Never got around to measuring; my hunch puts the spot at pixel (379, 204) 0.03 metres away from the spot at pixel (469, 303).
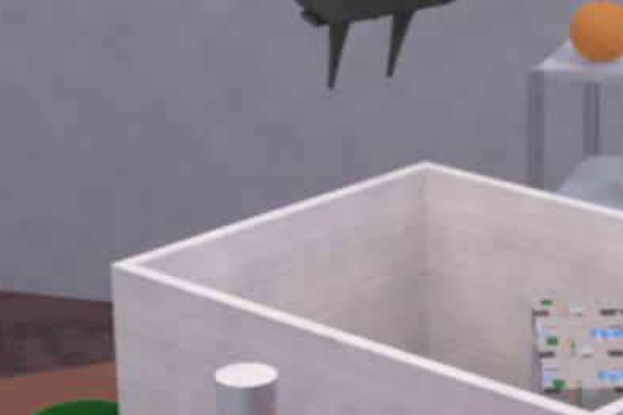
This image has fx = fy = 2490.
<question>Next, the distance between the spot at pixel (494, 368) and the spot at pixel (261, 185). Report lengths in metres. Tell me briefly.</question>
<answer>Around 2.57 metres.</answer>
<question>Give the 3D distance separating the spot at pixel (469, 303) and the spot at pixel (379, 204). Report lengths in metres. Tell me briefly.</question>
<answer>They're about 0.1 metres apart.</answer>
